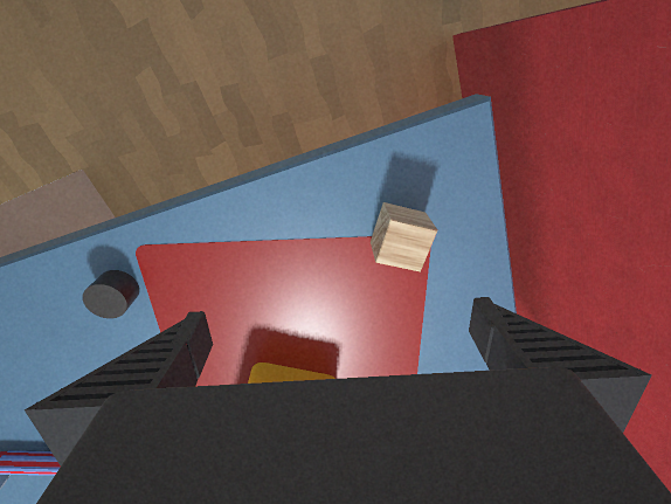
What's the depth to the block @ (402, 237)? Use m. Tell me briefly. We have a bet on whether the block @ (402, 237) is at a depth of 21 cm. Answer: Close to 0.242 m.
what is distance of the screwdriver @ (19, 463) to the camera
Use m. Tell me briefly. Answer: Close to 0.367 m.
